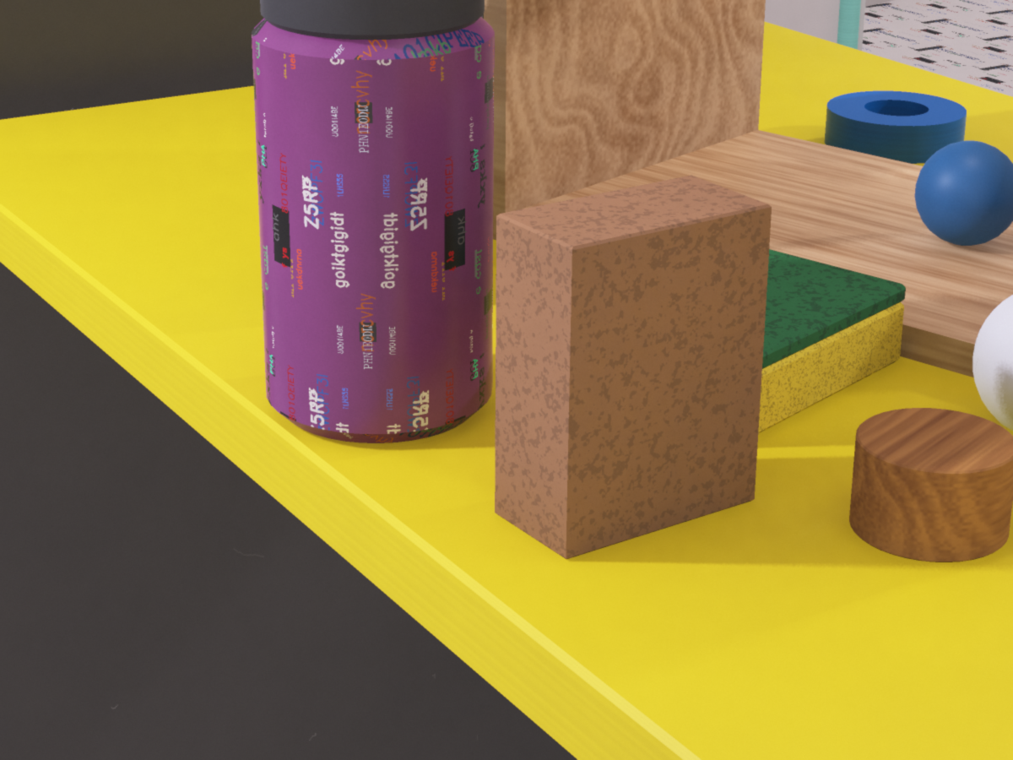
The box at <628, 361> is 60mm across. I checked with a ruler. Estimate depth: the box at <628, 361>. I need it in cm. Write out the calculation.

Actual size = 6.0 cm, as given
Edges: (496, 366), (762, 368)
Apparent size = sqrt((762 - 496)**2 + (368 - 366)**2) = 266 px
Focal length ~ 2040 px
Depth = focal length * actual size / apparent size = 2040 * 6.0 / 266 = 46.0 cm
